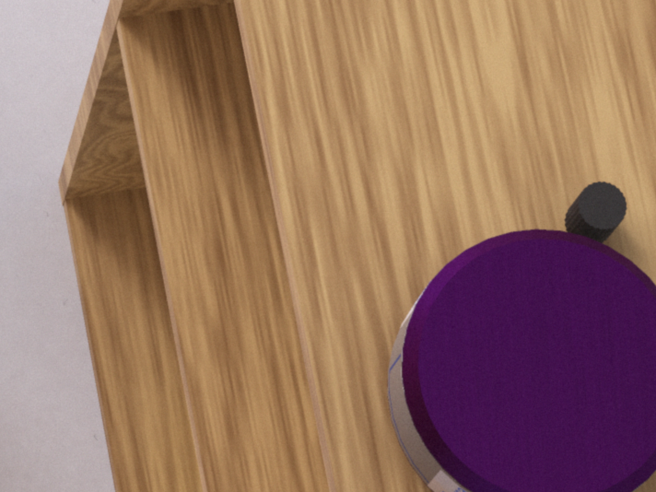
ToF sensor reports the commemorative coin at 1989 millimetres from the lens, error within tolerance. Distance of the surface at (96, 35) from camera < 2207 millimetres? yes
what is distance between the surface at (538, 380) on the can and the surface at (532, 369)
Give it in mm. 4 millimetres
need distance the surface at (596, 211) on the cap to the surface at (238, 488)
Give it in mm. 282 millimetres
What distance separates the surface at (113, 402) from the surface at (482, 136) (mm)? 506 millimetres
